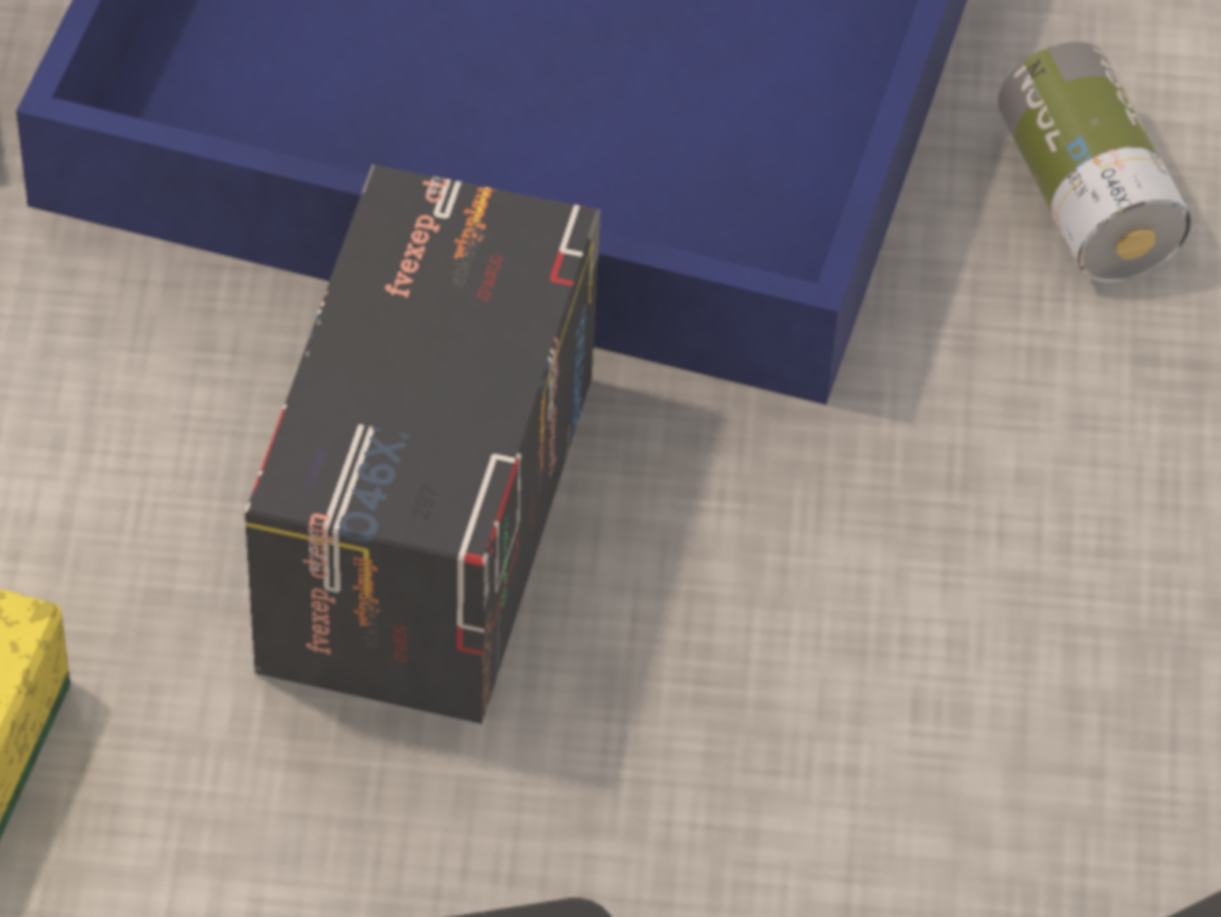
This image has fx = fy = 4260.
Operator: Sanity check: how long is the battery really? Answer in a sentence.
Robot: The true length of the battery, not its pixel size, is 6.9cm.
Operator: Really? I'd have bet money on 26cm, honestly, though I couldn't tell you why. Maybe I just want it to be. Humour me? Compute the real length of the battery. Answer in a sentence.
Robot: The overall length of the battery works out to 6.9cm.
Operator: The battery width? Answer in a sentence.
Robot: The battery has a width of 3.2cm.
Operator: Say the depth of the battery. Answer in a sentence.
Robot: The range from the camera to the battery is 116cm.
